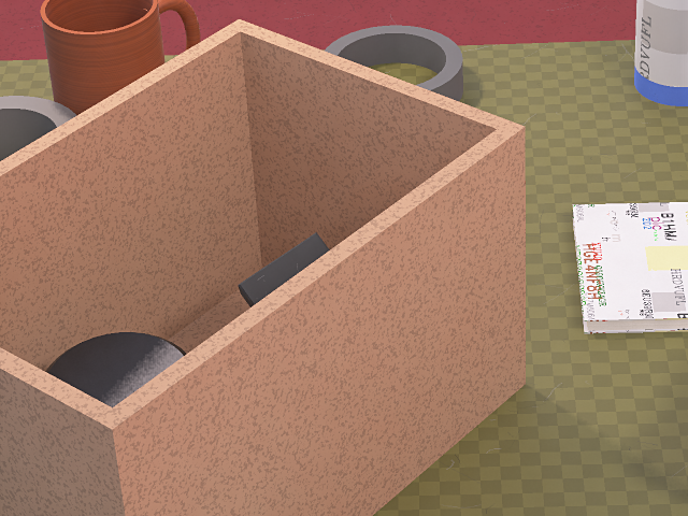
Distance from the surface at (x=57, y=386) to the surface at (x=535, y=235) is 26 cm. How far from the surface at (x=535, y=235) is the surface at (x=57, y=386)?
I get 26 cm.
